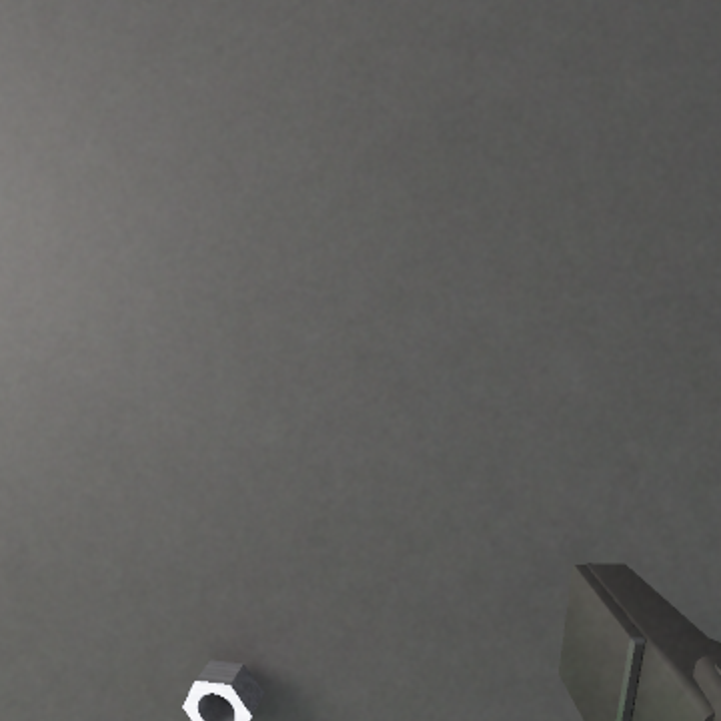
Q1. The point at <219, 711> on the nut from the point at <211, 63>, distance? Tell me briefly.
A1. The distance is about 17.9 centimeters.

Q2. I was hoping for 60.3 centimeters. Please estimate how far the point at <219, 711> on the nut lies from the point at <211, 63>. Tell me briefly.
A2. Around 17.9 centimeters, point to point.

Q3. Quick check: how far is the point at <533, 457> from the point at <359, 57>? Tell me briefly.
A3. Somewhere around 10 centimeters.

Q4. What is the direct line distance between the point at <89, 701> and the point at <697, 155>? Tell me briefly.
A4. Looks like 23.1 centimeters.

